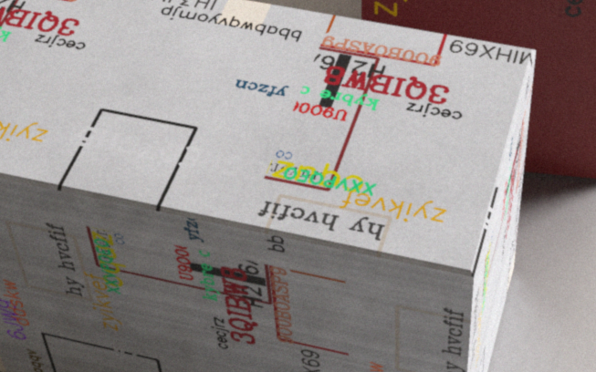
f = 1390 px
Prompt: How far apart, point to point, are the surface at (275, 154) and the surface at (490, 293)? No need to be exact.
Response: The distance is about 6 cm.

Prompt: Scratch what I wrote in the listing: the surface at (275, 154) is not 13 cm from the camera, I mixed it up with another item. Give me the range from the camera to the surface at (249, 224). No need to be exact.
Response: 26 cm, roughly.

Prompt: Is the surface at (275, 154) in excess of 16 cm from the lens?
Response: yes

